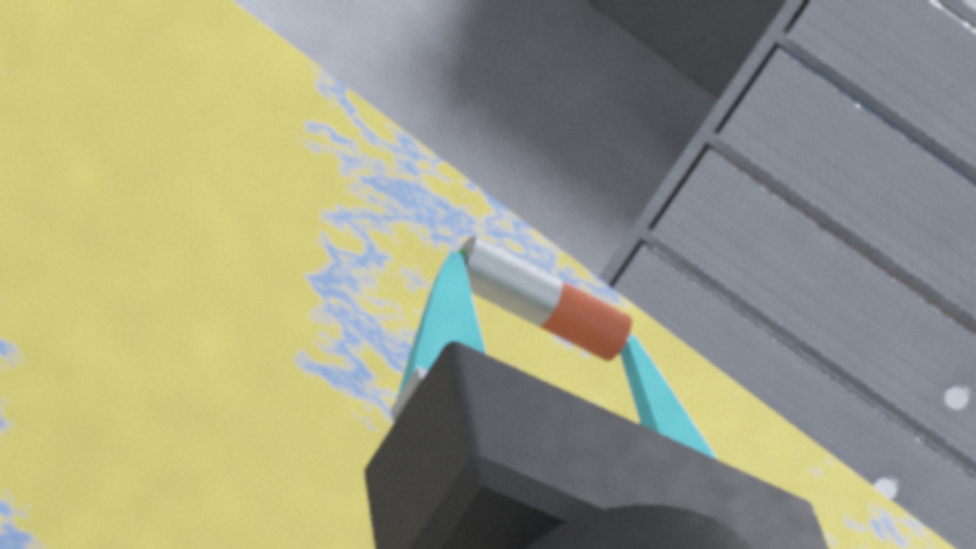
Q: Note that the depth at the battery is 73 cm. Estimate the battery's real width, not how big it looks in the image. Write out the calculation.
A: Distance from the camera = 73.0 cm (as stated)
Endpoints: (529, 322), (552, 276)
Span in the image = √((552 − 529)² + (322 − 276)²) = 51 px
Focal length ≈ 2720 px
Real span = distance from the camera × span in the image ÷ focal length = 73.0 × 51 ÷ 2720 = 1.4 cm
